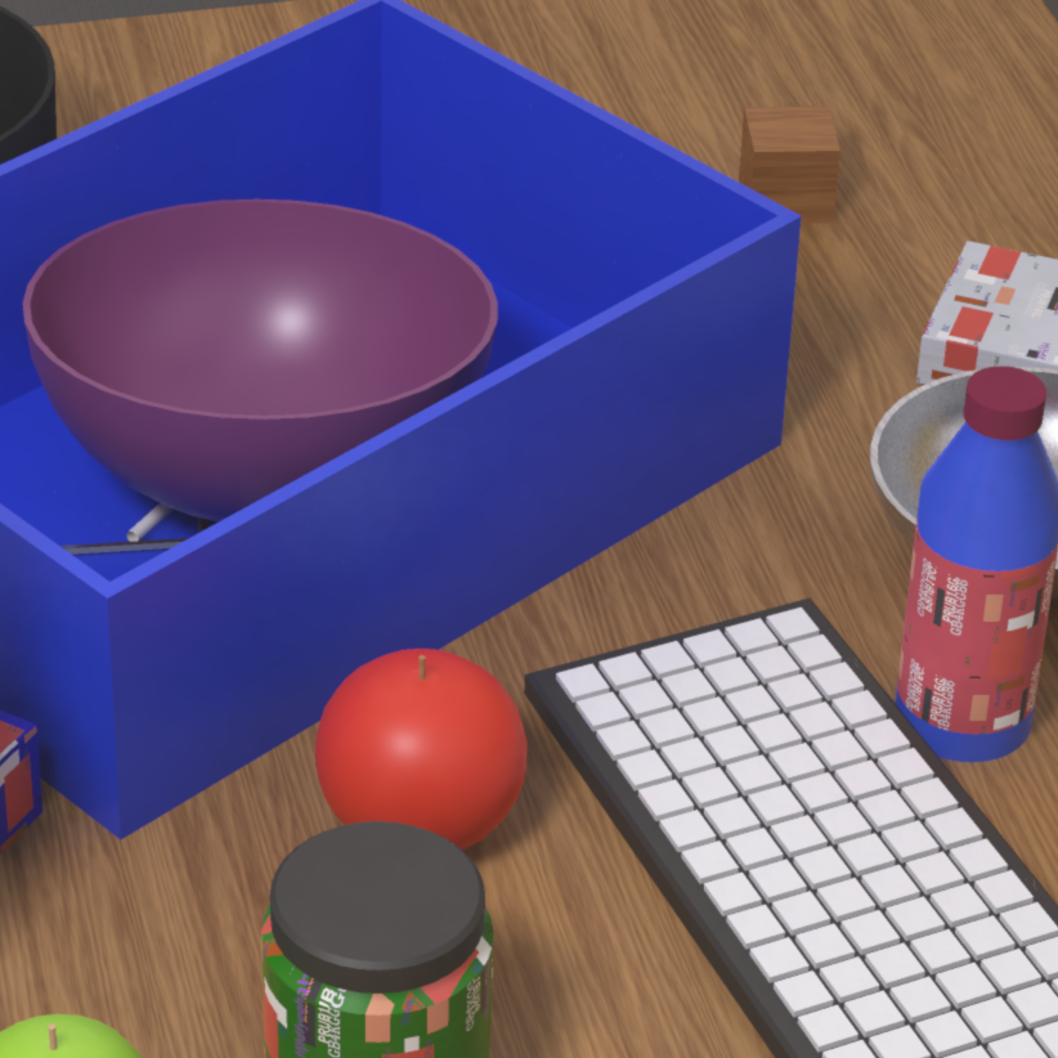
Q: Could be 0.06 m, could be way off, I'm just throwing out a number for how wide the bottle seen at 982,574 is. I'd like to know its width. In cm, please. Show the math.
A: Distance ≈ 142.1 cm
Edges: (912, 554), (1053, 573)
Apparent size = √((1053 - 912)² + (573 - 554)²) = 142 px
Focal length ≈ 3680 px
True size = distance × apparent size / focal length = 142.1 × 142 / 3680 = 5.5 cm
